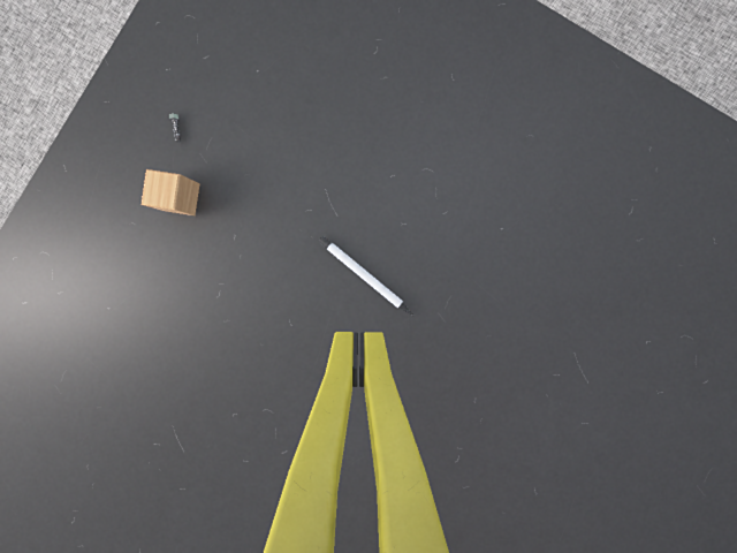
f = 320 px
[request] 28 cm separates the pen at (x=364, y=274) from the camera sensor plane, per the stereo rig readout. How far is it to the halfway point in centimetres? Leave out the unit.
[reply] 14
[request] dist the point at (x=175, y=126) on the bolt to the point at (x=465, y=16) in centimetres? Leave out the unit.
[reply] 28
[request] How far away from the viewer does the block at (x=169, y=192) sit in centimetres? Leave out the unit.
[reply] 26.6
